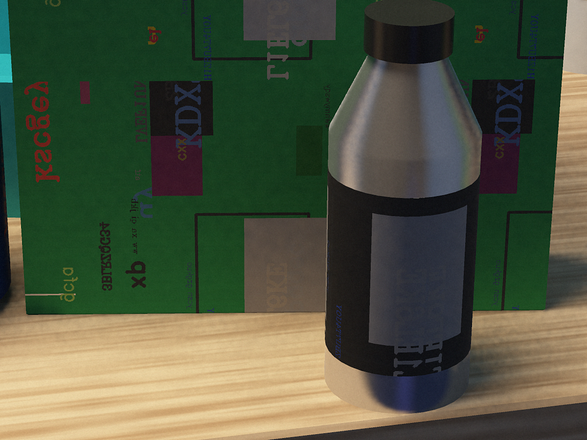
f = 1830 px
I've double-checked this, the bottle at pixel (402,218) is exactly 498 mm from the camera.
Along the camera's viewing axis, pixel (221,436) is 511 mm out.
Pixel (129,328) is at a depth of 570 mm.
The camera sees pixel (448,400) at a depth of 528 mm.
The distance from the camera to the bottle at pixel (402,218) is 498 mm.
